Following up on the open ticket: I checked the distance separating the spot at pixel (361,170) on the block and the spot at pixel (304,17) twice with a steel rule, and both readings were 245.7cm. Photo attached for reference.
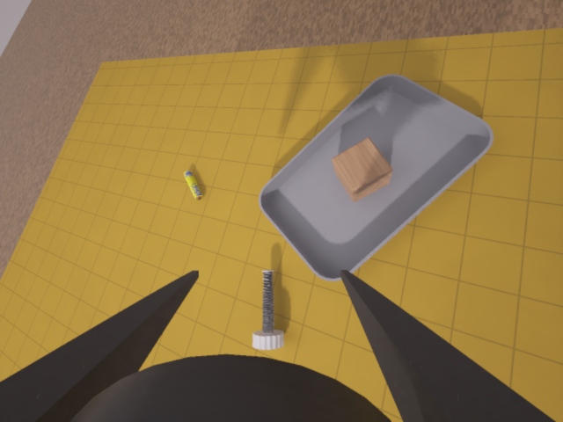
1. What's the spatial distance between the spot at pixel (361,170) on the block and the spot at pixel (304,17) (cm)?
245.7cm
